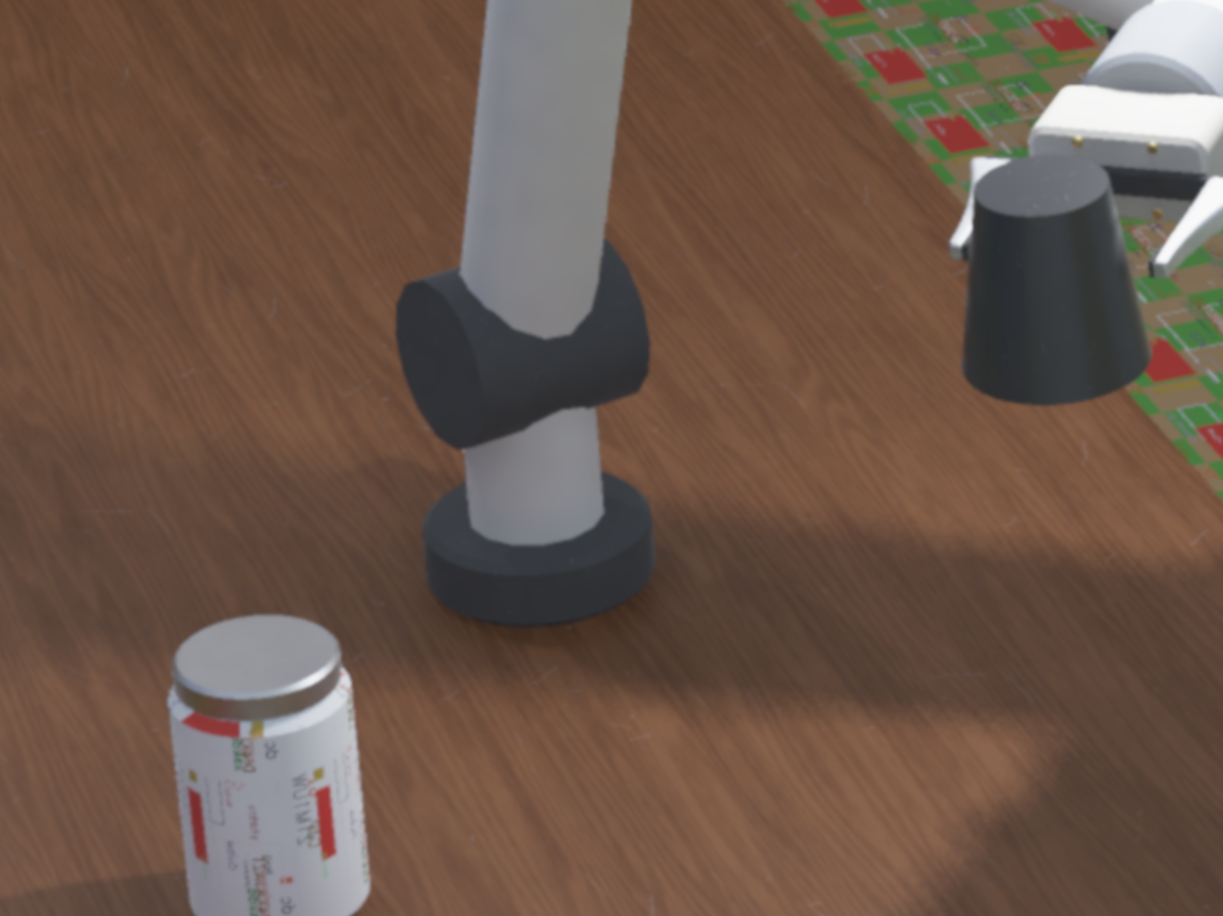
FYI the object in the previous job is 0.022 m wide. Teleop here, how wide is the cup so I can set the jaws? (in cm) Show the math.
Depth ≈ 275.7 cm
Edges: (967, 280), (1133, 280)
Size in pixels = 1133 - 967 = 166 px
Focal length ≈ 6640 px
True size = depth × size in pixels / focal length = 275.7 × 166 / 6640 = 6.9 cm
